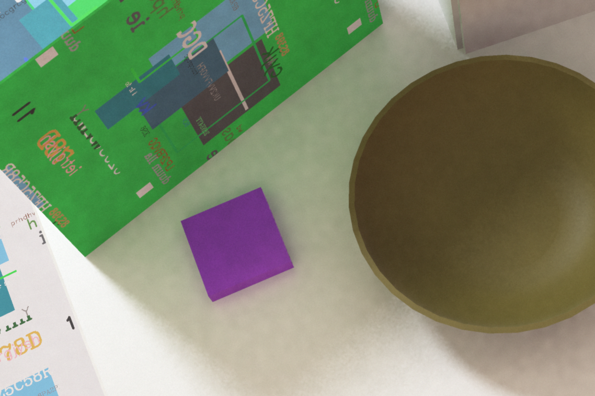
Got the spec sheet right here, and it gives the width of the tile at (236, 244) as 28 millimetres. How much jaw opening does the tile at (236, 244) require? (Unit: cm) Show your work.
Real size = 2.8 cm, as given
So the width is 2.8 cm.
